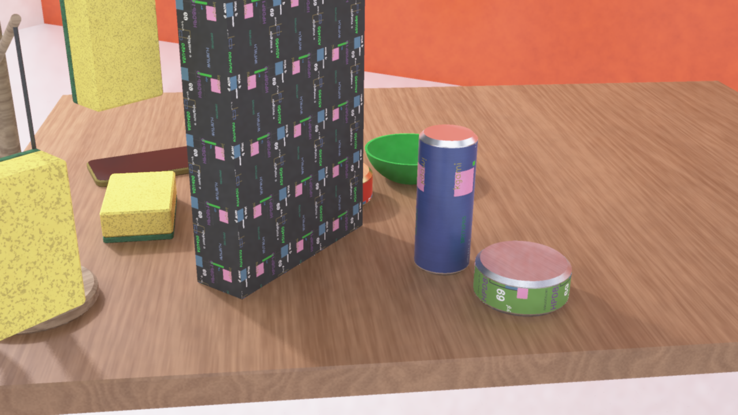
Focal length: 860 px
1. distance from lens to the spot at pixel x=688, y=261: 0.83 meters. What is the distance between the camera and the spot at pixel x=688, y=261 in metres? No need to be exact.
0.83 meters
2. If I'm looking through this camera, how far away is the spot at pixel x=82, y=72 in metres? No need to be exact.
roughly 0.65 meters
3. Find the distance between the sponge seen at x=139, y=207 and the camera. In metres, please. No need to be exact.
roughly 0.85 meters
